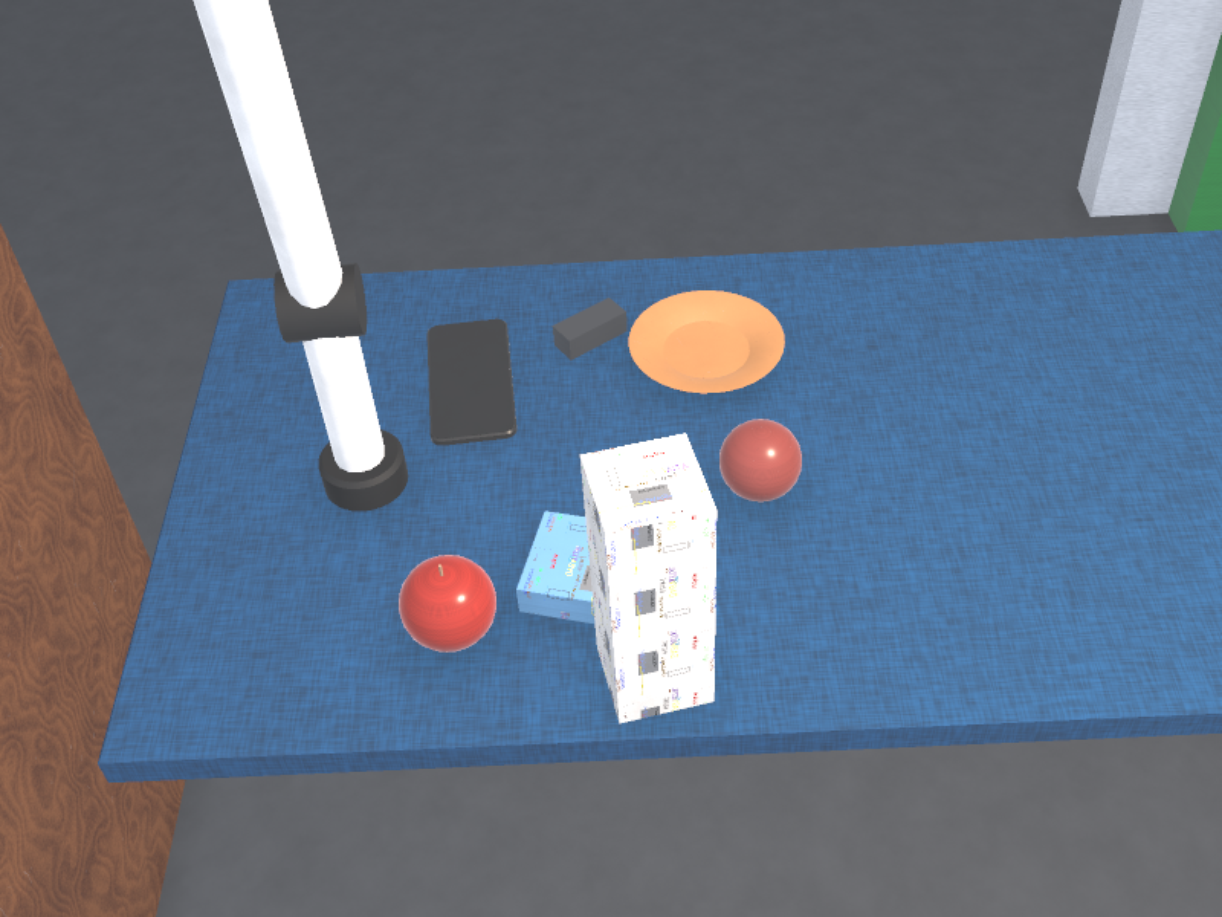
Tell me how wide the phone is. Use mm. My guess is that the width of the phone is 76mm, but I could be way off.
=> 72mm.
